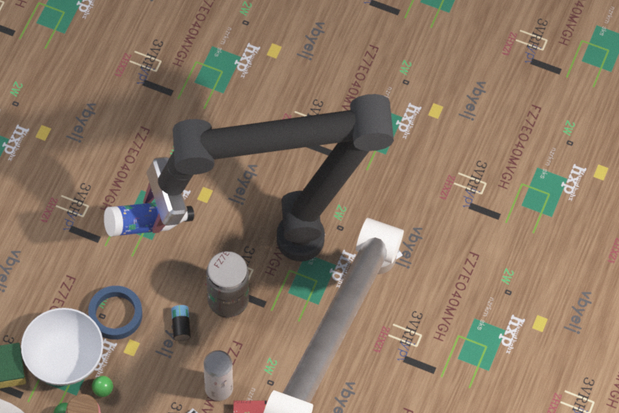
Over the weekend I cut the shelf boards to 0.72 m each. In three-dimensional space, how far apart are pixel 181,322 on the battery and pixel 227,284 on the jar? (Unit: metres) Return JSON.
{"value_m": 0.15}

